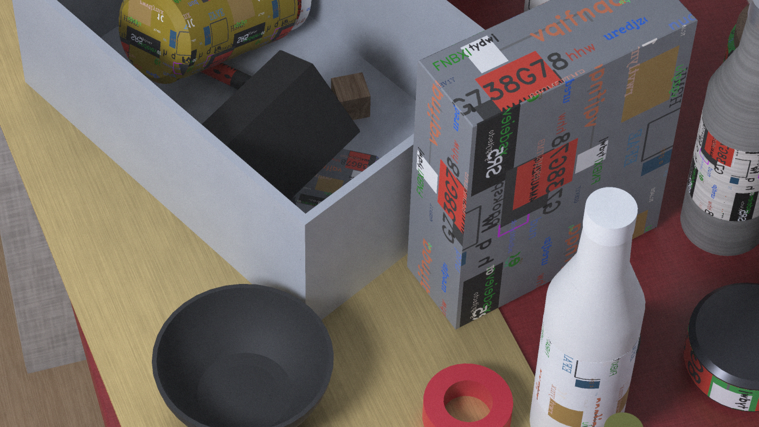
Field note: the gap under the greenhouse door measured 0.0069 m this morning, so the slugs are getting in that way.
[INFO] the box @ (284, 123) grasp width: 0.08 m
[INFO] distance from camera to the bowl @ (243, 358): 1.51 m
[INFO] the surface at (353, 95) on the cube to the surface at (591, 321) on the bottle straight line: 0.34 m
